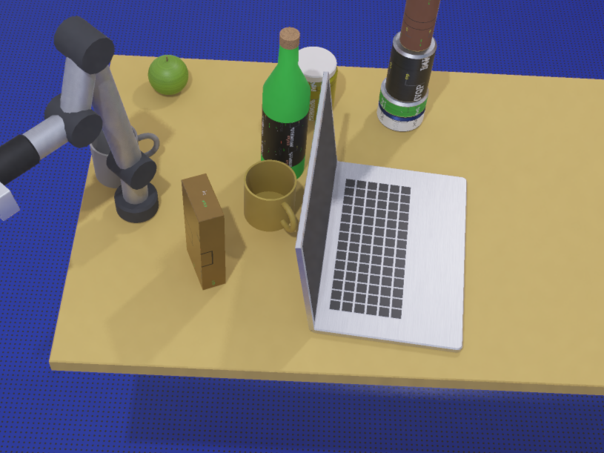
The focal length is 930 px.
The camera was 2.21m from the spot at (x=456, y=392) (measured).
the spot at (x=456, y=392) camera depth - 2.21m.
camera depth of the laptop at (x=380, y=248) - 1.51m.
